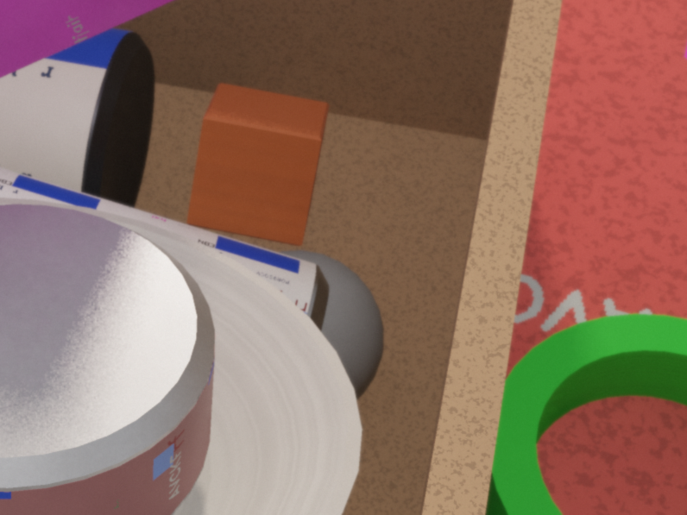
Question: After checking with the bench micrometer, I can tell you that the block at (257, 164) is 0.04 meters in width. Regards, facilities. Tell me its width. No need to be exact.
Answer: For the block at (257, 164), the width is 0.04 meters.

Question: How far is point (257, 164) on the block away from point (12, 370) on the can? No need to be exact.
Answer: The Euclidean distance from point (257, 164) on the block to point (12, 370) on the can measures 0.16 meters.

